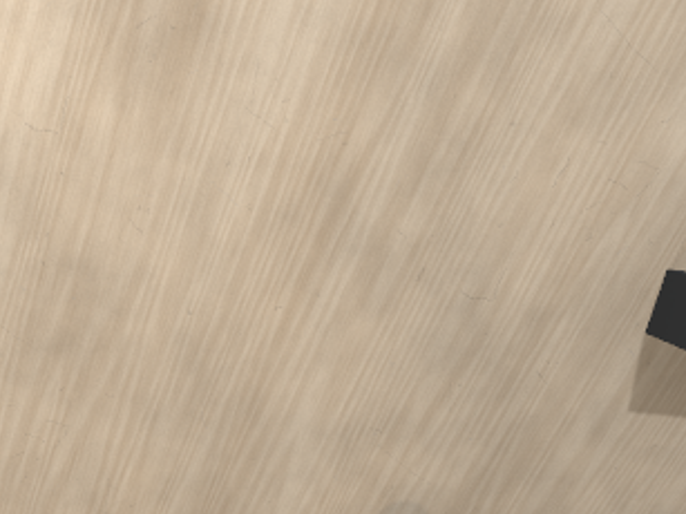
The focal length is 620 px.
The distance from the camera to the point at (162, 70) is 213 mm.
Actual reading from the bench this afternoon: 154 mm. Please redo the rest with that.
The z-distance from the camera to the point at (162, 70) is 154 mm.
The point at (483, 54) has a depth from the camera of 170 mm.
